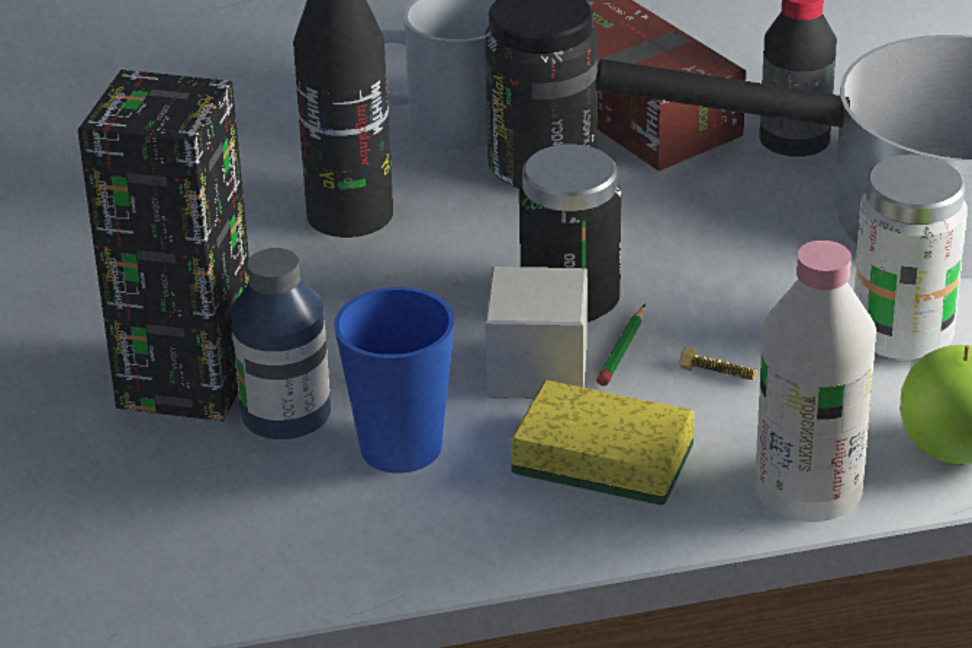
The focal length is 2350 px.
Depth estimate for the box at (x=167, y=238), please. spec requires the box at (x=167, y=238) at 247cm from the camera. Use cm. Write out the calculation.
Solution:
True size ≈ 9.2 cm
Endpoints: (95, 253), (246, 238)
Apparent size = sqrt((246 - 95)^2 + (253 - 238)^2) = 152 px
Depth = focal length * true size / apparent size = 2350 * 9.2 / 152 = 142.2 cm
